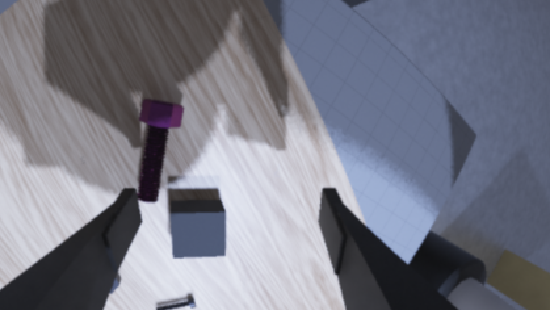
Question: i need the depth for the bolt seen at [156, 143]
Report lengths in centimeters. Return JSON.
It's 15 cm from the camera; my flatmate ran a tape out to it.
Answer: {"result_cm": 15}

